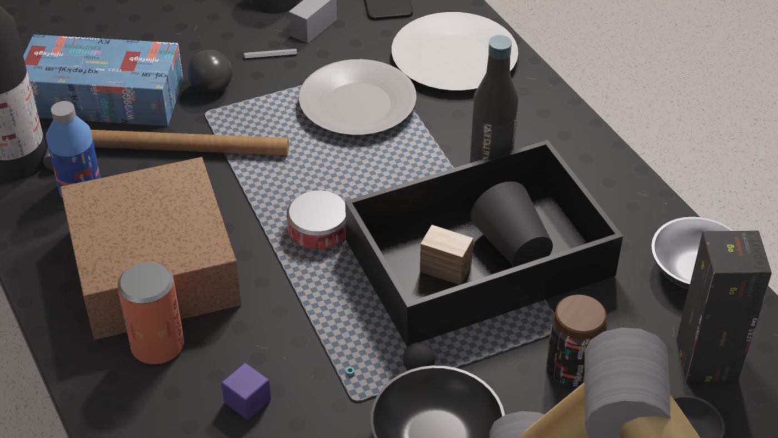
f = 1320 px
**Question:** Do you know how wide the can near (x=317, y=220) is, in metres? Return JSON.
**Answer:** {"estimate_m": 0.08}

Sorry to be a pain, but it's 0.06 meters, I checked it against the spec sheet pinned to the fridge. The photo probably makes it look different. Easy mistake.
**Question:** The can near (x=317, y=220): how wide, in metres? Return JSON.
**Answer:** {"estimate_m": 0.06}

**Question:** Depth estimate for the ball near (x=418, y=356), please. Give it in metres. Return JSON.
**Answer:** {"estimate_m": 1.23}

